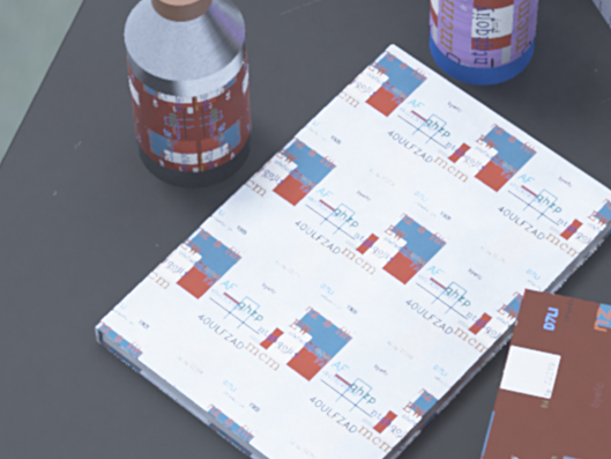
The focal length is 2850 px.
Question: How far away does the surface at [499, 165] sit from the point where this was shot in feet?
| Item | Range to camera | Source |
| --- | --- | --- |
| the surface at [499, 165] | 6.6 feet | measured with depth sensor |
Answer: That's 6.6 feet.

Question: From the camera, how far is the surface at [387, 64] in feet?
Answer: 6.8 feet from the camera.

